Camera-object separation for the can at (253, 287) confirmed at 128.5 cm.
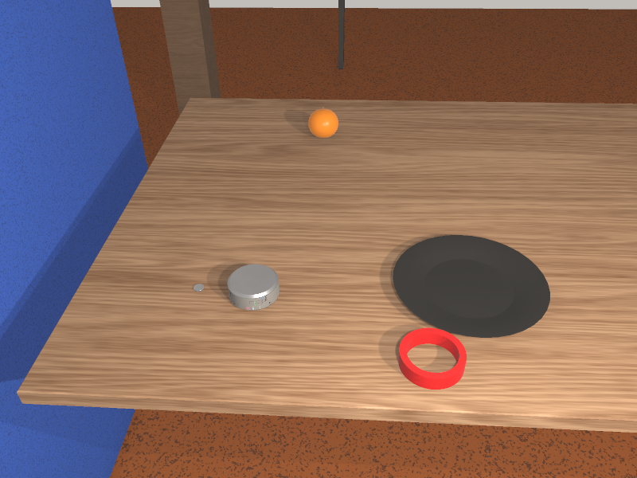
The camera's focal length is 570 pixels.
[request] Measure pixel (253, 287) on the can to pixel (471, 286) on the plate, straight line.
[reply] The distance from pixel (253, 287) on the can to pixel (471, 286) on the plate is 50.7 cm.
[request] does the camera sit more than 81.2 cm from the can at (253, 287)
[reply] Yes.
